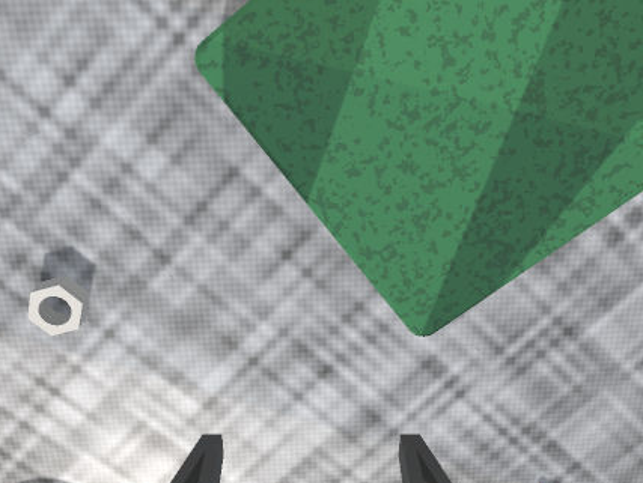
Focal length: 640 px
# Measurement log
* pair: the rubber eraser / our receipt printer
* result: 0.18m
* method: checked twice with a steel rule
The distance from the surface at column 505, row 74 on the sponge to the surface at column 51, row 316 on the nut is 0.125m.
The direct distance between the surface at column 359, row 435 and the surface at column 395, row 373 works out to 0.023m.
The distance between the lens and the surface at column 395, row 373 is 0.181m.
